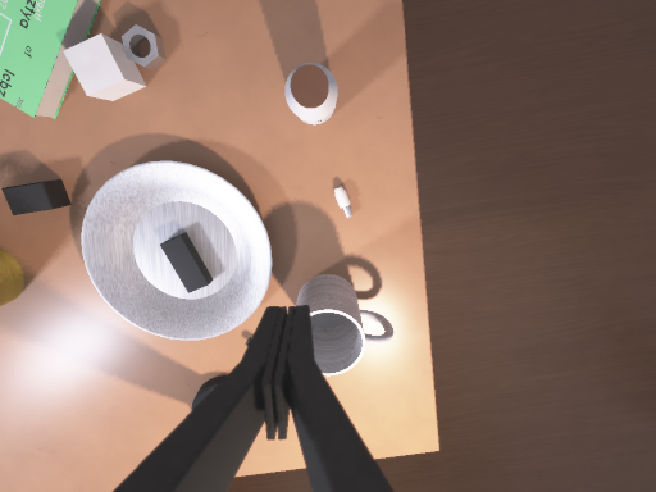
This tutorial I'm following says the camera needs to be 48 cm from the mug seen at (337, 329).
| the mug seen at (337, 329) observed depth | 42.3 cm |
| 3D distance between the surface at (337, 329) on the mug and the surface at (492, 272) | 85.7 cm |
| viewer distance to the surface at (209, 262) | 40.5 cm |
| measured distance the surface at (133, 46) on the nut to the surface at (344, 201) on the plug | 26.1 cm |
